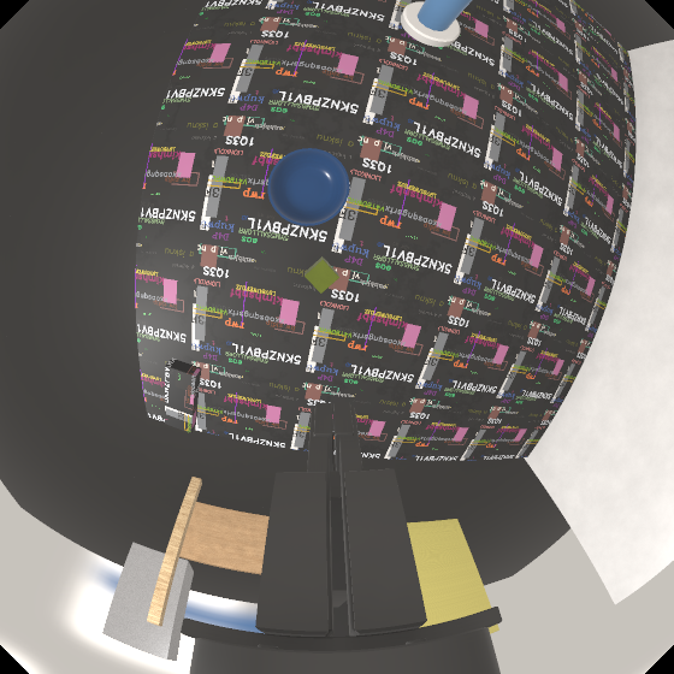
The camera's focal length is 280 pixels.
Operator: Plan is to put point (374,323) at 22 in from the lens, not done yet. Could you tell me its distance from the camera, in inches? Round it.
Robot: Depth: 16 in.
